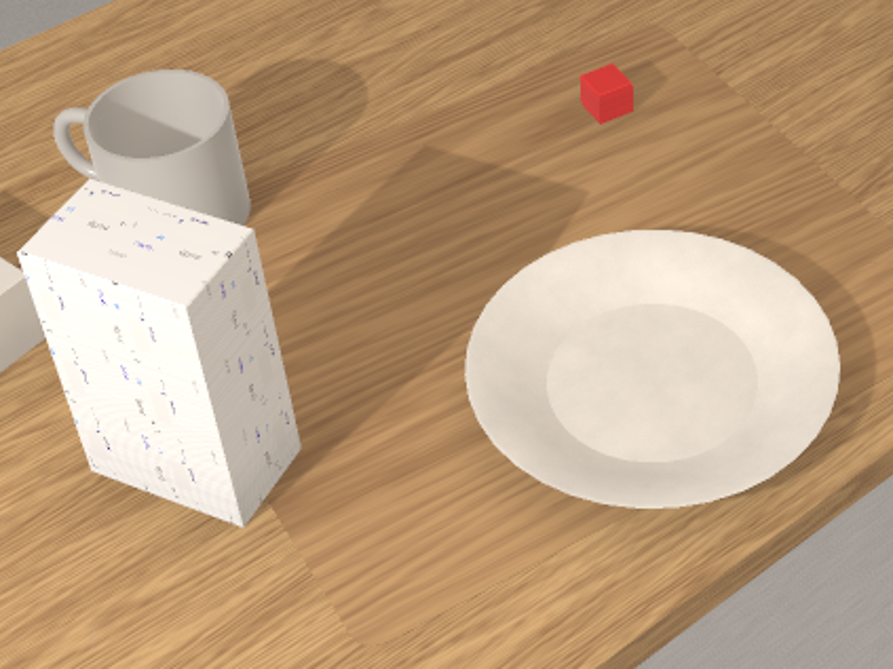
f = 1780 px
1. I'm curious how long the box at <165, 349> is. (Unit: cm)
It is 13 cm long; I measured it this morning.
13 cm
